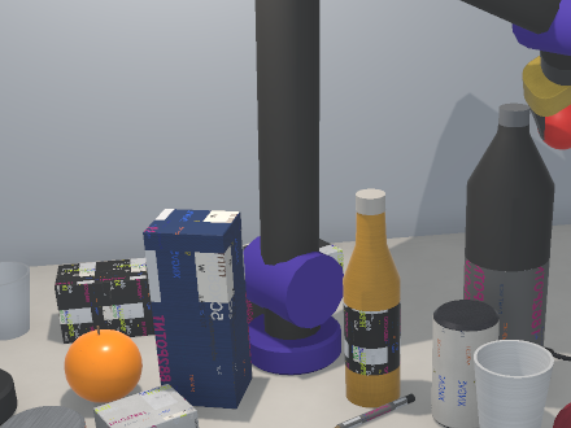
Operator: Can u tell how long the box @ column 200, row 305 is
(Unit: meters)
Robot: Roughly 0.212 m at its longest.
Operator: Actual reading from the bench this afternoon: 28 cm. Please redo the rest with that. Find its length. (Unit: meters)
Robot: The answer is 0.28 m.
